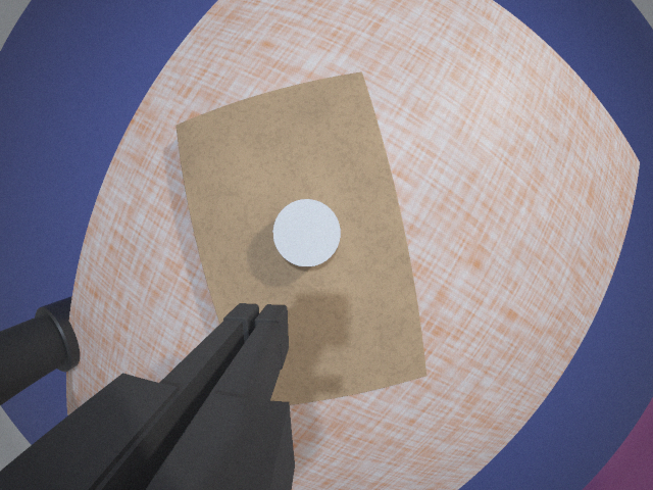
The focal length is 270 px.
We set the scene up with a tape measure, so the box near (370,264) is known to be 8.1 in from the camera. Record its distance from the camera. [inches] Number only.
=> 8.1
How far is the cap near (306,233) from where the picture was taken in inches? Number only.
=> 7.1
